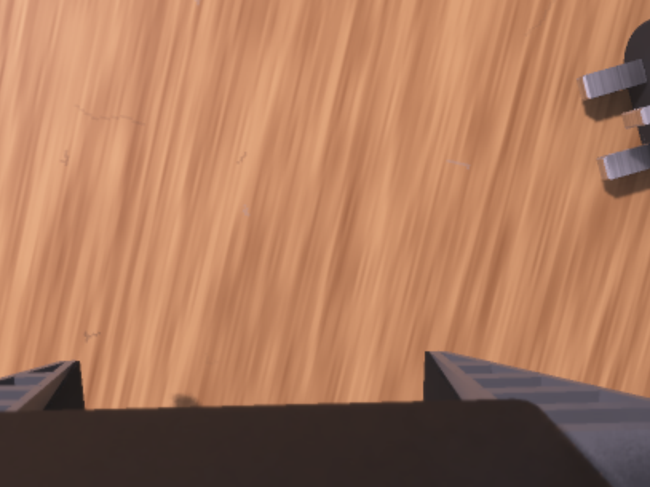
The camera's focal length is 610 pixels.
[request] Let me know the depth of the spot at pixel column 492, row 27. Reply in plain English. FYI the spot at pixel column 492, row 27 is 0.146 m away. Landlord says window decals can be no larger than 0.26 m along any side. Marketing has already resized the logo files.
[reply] In camera coordinates, the spot at pixel column 492, row 27 has a depth of 0.146 m.
